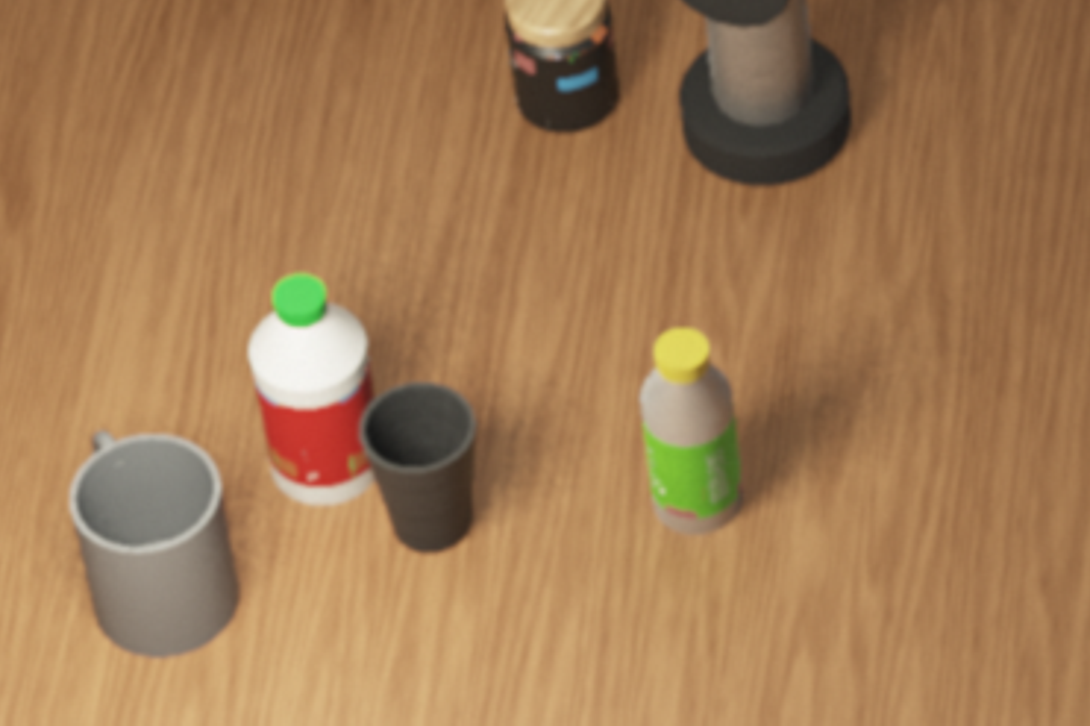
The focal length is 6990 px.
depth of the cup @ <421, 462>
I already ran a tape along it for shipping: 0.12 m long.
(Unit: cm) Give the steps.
Real span: about 12.0 cm, as given
Opposite edges: (417, 383), (417, 551)
Apparent span = 551 - 383 = 168 px
Depth = focal length * real span / apparent span = 6990 * 12.0 / 168 = 499.3 cm
